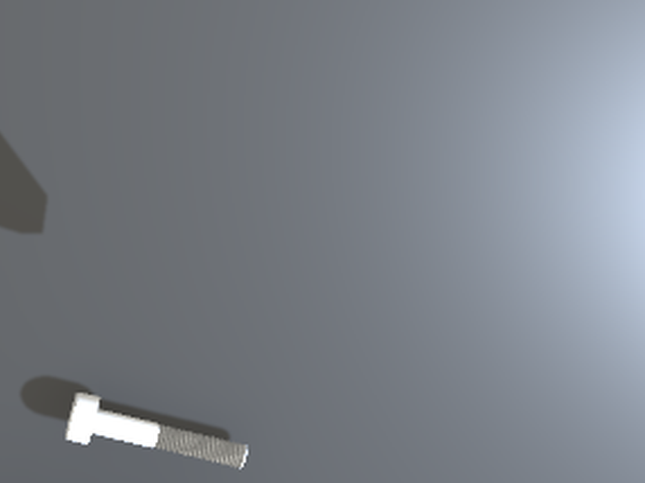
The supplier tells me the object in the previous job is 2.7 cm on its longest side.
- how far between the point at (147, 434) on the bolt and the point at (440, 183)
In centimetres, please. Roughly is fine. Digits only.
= 9
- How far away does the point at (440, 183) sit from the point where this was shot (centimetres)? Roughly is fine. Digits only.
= 19
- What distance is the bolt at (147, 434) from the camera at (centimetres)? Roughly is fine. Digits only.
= 19
